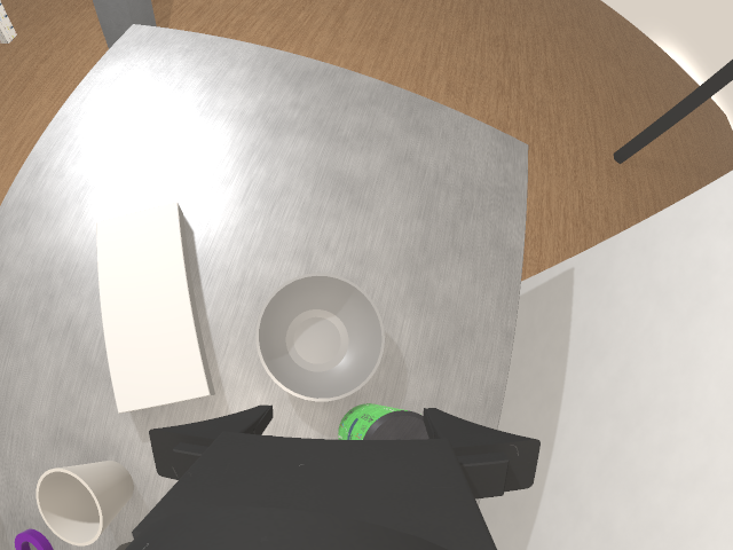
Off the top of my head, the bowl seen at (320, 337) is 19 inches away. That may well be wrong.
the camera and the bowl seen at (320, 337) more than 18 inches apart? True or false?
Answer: false
